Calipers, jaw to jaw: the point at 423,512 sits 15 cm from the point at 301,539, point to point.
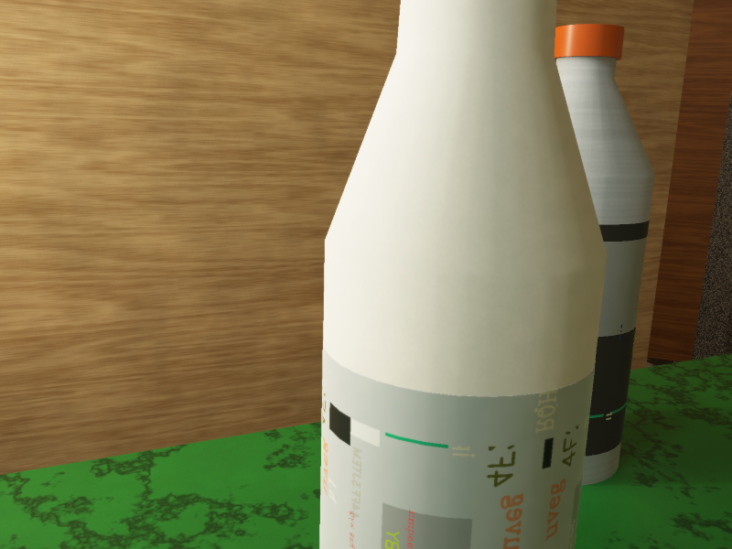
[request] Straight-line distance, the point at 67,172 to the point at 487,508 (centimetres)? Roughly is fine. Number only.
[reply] 53
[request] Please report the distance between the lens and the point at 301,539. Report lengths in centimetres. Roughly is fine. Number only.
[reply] 26
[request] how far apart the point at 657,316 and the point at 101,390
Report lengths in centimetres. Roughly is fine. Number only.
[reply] 218
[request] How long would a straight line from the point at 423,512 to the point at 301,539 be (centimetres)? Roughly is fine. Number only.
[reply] 15
